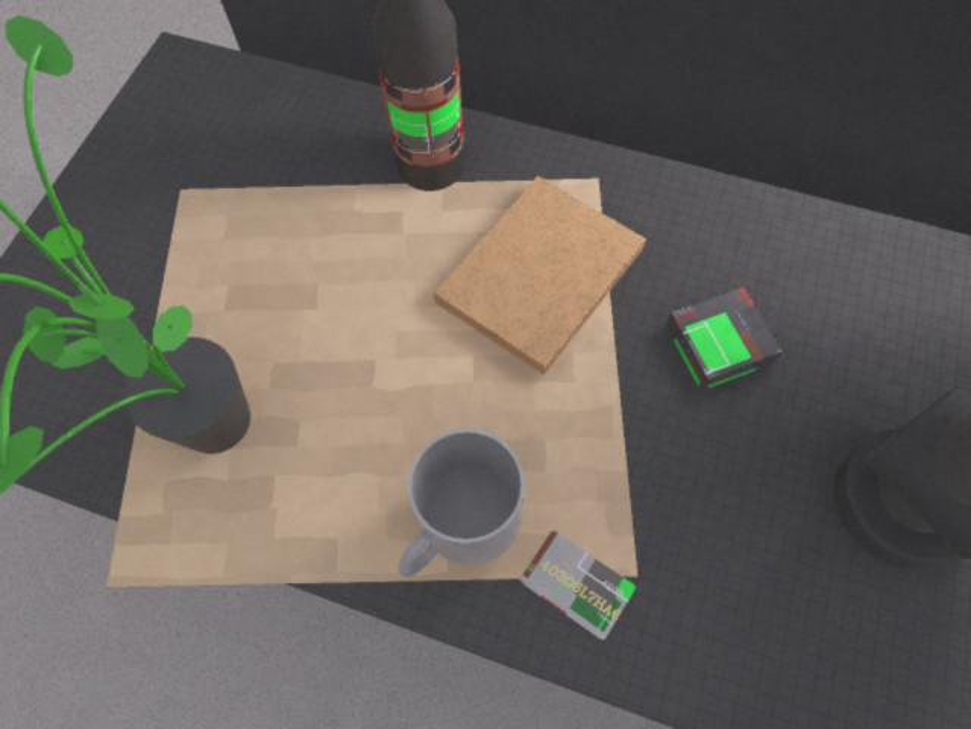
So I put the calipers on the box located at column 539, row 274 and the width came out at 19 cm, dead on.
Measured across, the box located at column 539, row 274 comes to 19 cm.
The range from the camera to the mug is 92 cm.
